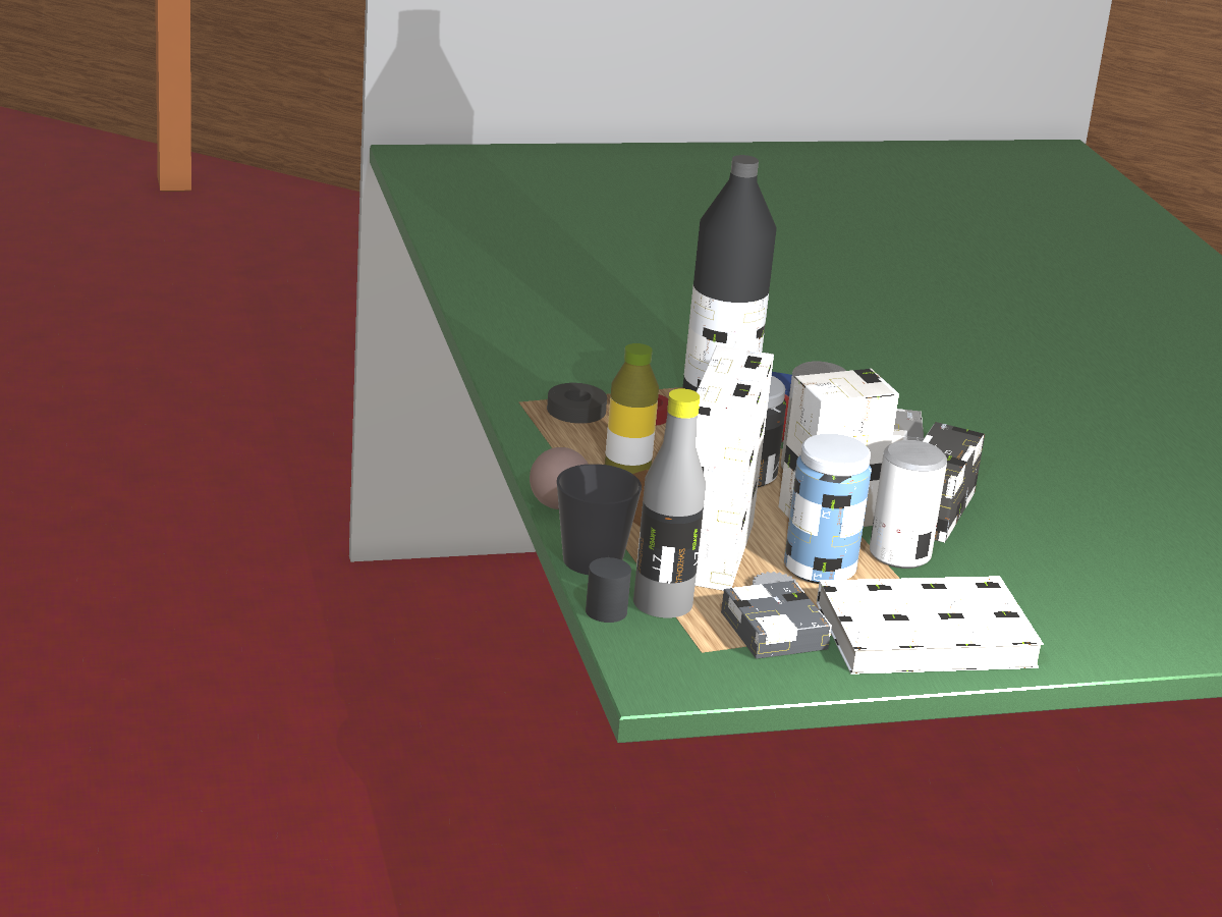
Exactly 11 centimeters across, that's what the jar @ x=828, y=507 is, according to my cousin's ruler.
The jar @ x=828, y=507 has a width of 11 centimeters.
